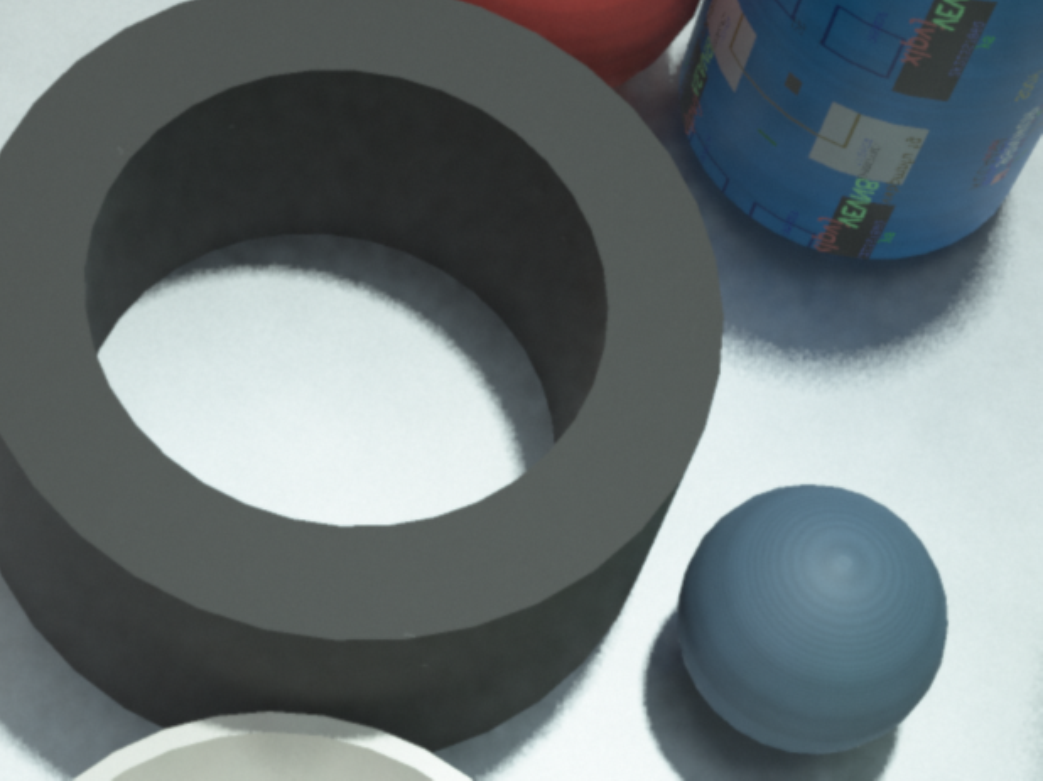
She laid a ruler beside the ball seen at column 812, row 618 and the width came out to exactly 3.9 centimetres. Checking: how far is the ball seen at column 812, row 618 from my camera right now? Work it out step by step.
Actual size = 3.9 cm, as given
Edges: (677, 619), (947, 619)
Size in pixels = 947 - 677 = 270 px
Focal length ≈ 2840 px
Depth = focal length * actual size / size in pixels = 2840 * 3.9 / 270 = 41.0 cm
